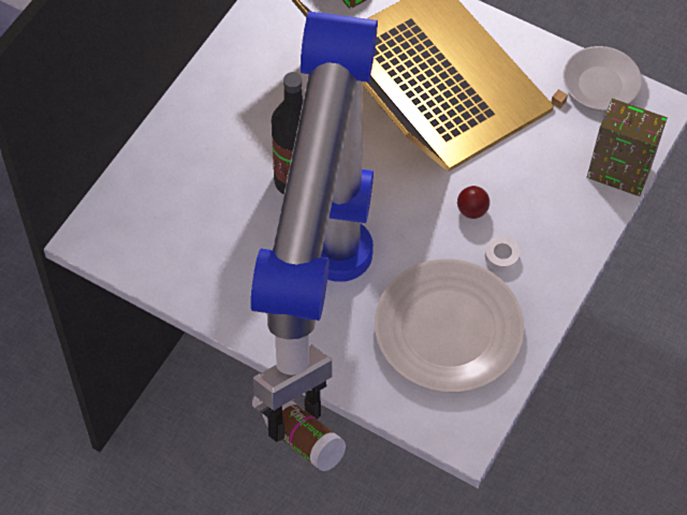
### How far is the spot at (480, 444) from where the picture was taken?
2.65 meters.

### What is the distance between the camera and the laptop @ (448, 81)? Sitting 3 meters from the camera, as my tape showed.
Using the given value, 3 meters.

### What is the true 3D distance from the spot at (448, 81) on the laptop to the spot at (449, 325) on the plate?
Straight line: 0.5 meters.

